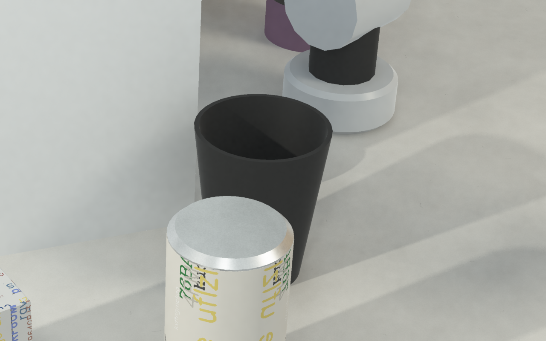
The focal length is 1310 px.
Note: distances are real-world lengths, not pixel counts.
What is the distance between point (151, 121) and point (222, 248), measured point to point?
roughly 20.4 cm
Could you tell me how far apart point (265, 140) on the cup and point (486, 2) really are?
roughly 47.4 cm
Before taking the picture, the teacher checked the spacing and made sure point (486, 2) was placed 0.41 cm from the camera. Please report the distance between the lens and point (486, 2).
I think there's been a mix-up: it looks like 124.8 cm, not 0.41 cm.
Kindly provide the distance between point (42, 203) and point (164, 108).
roughly 10 cm
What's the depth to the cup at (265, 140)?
roughly 84.6 cm
